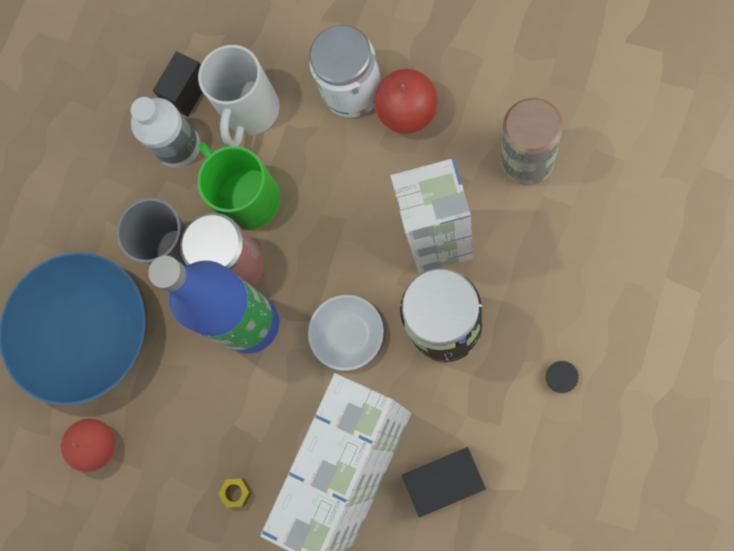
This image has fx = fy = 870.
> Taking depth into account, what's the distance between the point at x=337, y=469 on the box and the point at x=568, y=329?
Straight line: 366 millimeters.
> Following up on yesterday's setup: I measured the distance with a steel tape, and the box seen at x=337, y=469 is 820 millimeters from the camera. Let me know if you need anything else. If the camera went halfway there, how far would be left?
That comes to 410 millimeters.
